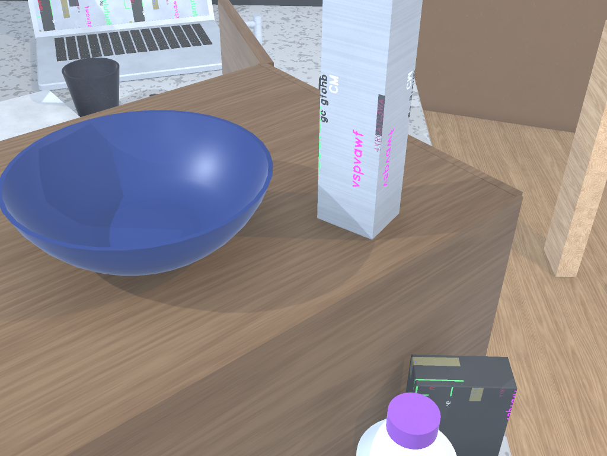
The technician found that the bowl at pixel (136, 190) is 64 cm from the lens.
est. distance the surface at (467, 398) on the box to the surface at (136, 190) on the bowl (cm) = 36.4
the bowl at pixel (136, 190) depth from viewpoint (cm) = 64
